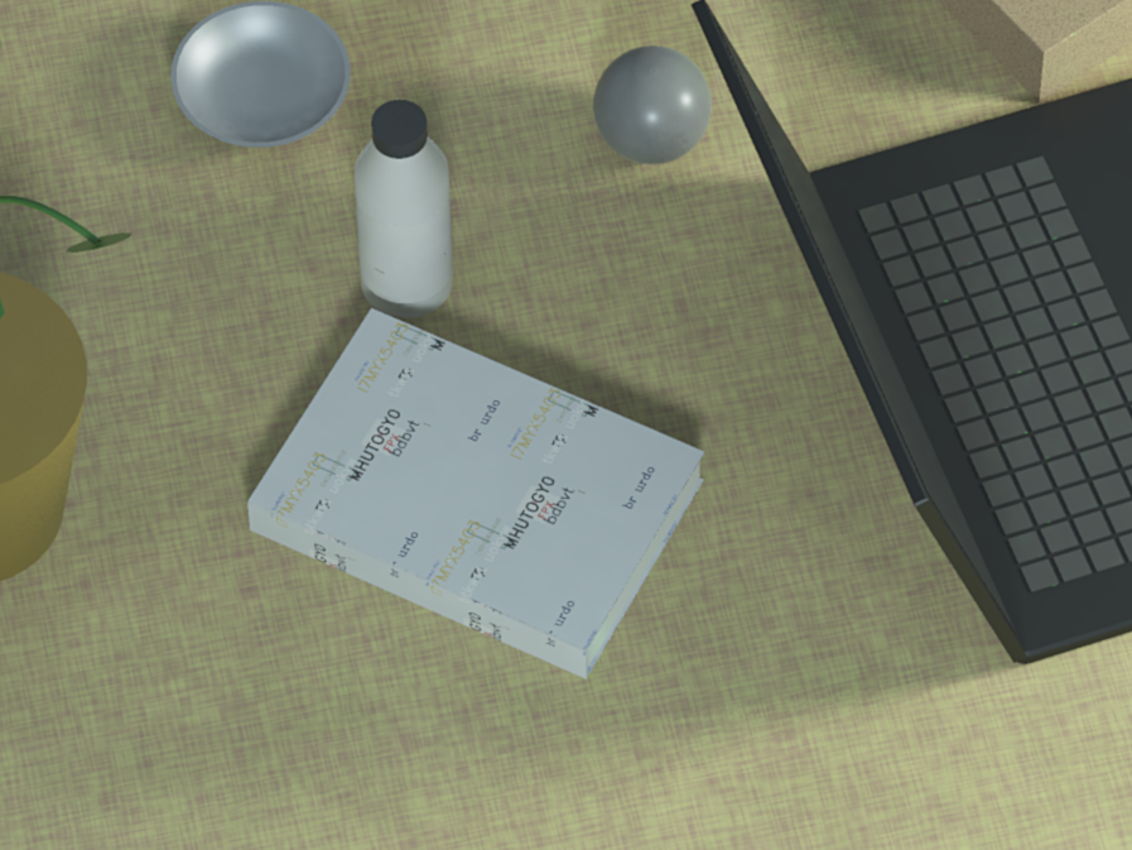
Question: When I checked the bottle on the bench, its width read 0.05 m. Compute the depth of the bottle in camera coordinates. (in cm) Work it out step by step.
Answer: Physical size ≈ 5.0 cm (from the question)
Edges: (357, 211), (449, 206)
Size in pixels = √((449 − 357)² + (211 − 206)²) = 92 px
Focal length ≈ 6280 px
Depth = focal length × physical size / size in pixels = 6280 × 5.0 / 92 = 341.3 cm
